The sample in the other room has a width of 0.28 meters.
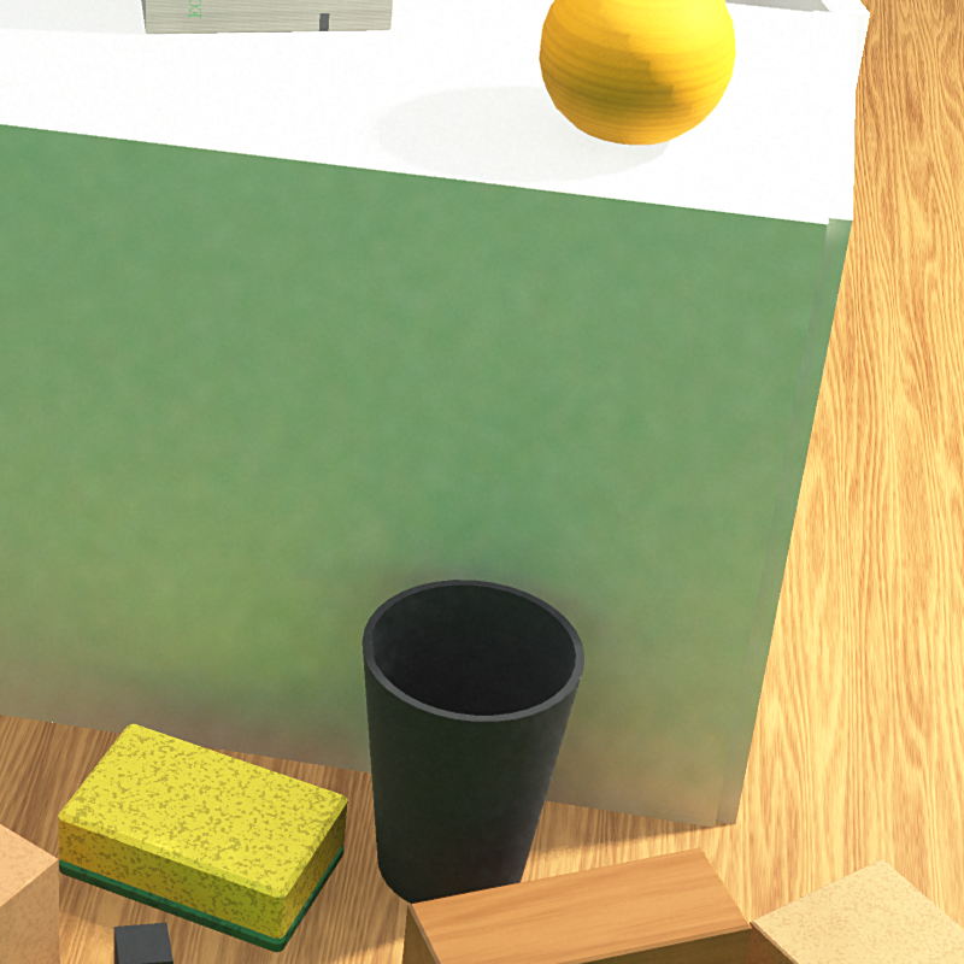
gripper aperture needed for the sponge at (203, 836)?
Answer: 0.063 meters.
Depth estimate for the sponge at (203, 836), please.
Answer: 0.927 meters.
